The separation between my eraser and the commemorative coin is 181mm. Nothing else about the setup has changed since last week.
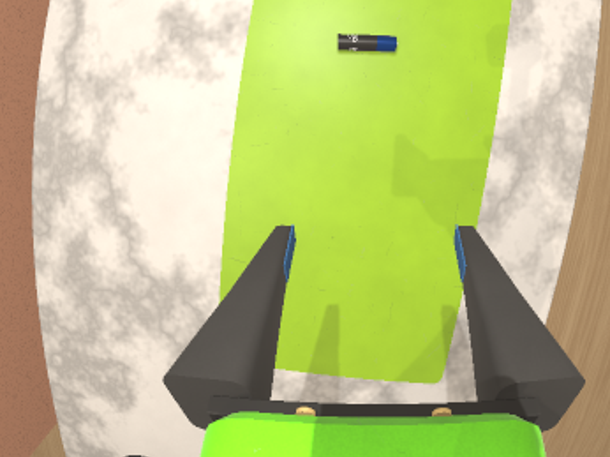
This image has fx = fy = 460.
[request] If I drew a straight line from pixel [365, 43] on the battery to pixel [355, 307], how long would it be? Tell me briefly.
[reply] Straight-line distance, pixel [365, 43] on the battery to pixel [355, 307]: 241mm.
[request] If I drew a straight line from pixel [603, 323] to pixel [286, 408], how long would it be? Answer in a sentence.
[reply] A string stretched from pixel [603, 323] to pixel [286, 408] would measure 1709mm.
